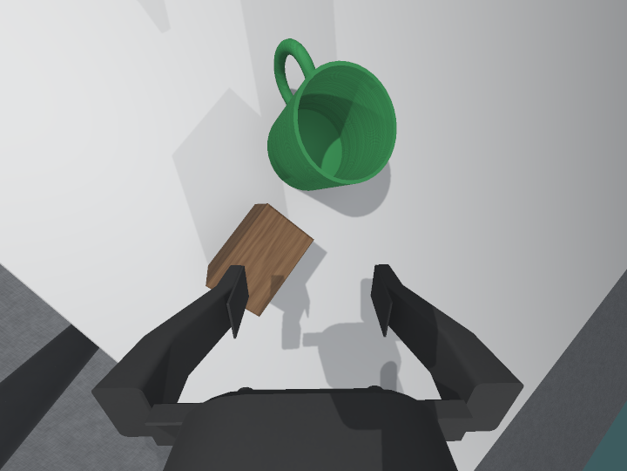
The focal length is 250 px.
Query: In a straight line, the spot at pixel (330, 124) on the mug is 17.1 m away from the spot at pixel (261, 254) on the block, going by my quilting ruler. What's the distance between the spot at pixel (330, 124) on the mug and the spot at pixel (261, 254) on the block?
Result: I think there's been a mix-up: it looks like 17.1 cm, not 17.1 m.
